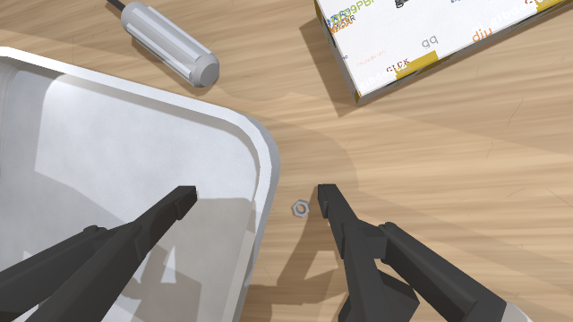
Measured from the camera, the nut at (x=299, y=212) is 6 inches away.
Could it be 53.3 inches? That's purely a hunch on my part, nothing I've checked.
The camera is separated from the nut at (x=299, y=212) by 6 inches.
